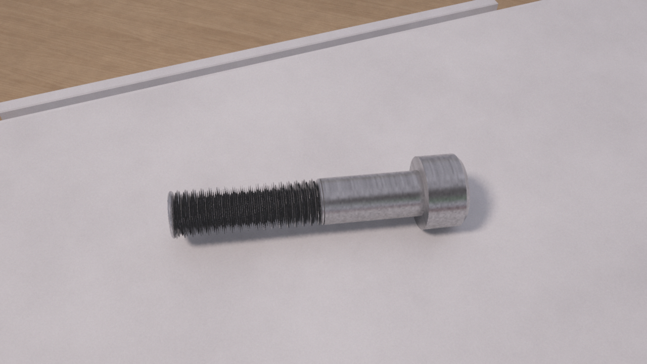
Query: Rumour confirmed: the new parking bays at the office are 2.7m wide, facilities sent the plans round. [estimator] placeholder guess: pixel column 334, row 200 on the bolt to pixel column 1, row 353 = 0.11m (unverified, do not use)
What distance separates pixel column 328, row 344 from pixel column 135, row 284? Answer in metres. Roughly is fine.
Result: 0.08m
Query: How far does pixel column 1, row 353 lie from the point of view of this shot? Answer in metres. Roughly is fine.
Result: 0.25m
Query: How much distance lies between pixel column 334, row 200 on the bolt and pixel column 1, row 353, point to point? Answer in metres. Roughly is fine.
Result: 0.14m
